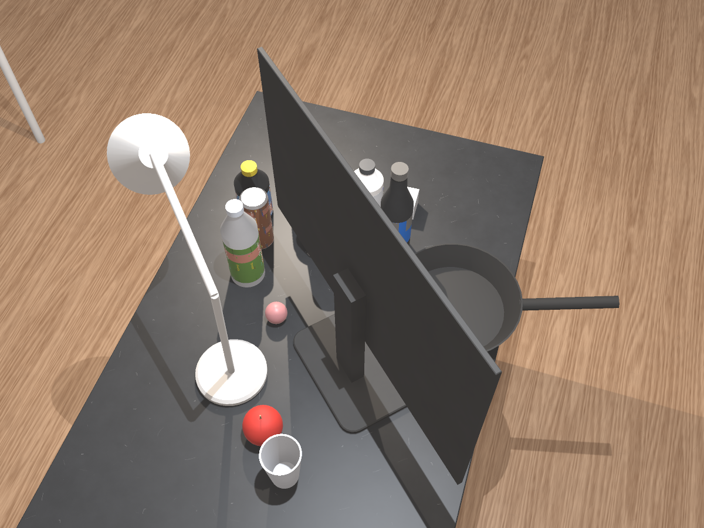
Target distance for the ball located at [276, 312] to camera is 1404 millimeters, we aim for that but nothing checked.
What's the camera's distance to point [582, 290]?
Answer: I'd estimate 2383 millimeters.
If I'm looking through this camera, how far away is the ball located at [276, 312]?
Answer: Estimated at 1386 millimeters.
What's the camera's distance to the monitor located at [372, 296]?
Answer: Somewhere near 1099 millimeters.
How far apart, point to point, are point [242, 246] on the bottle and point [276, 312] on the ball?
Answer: I get 137 millimeters.
